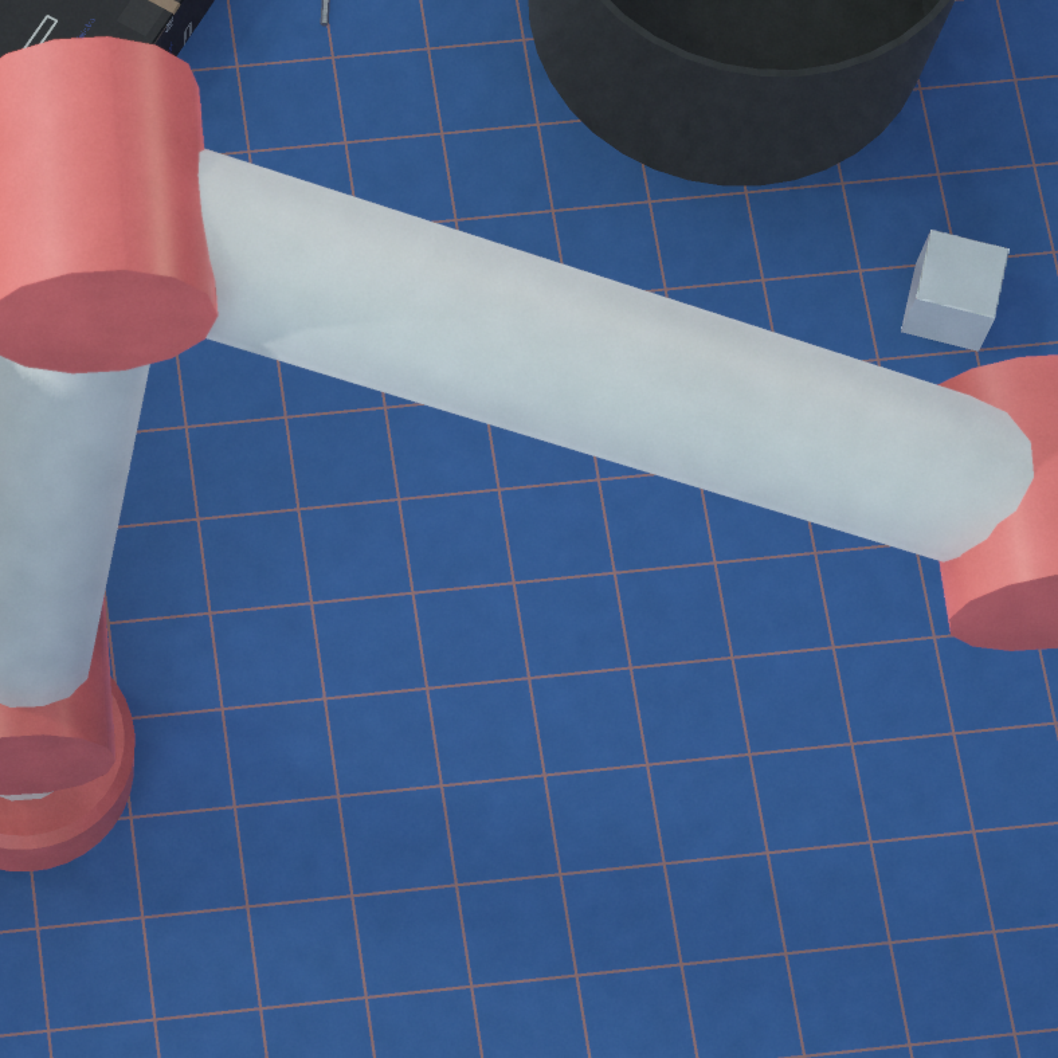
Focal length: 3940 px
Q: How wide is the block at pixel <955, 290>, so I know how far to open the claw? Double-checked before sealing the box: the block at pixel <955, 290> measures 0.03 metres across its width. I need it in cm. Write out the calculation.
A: Actual size ≈ 3.0 cm (your figure)
No estimate is needed, so the answer is 3.0 cm.
